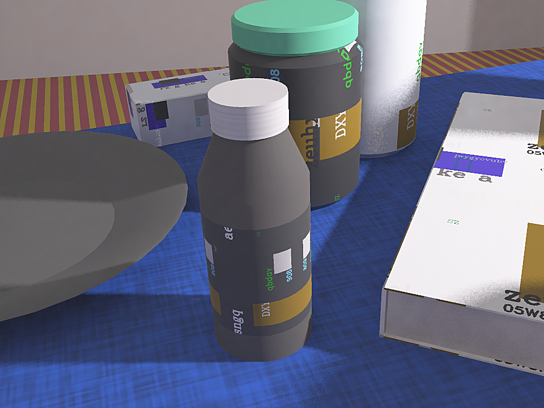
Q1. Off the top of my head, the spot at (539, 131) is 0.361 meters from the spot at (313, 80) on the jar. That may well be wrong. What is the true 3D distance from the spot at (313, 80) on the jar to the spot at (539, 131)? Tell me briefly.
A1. Close to 0.161 meters.

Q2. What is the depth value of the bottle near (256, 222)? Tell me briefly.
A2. Close to 0.237 meters.

